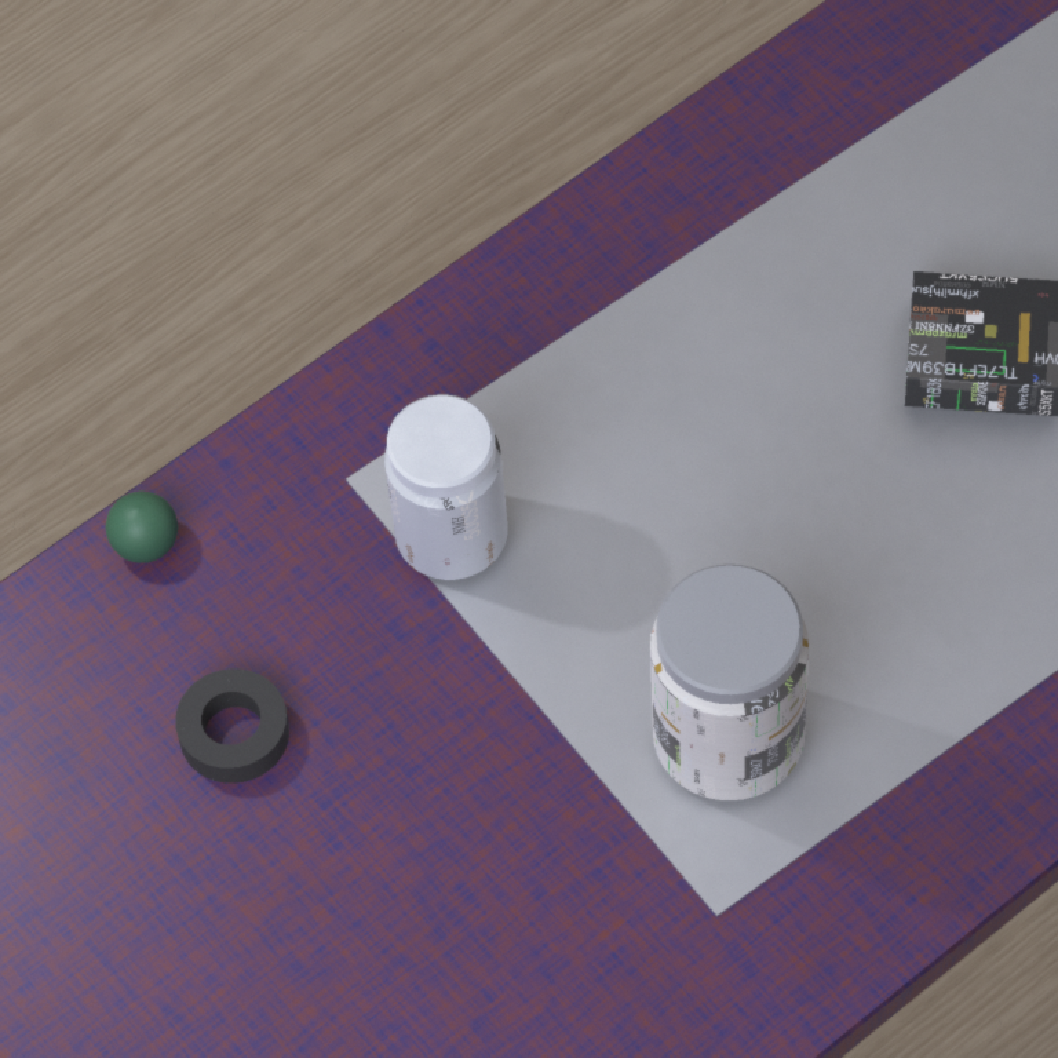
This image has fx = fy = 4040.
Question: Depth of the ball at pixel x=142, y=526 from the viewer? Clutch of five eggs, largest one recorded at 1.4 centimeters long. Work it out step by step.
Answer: Actual span ≈ 3.8 cm
Edges: (106, 527), (177, 527)
Span in pixels = 177 - 106 = 71 px
Distance from the camera = focal length * actual span / span in pixels = 4040 * 3.8 / 71 = 216.2 cm
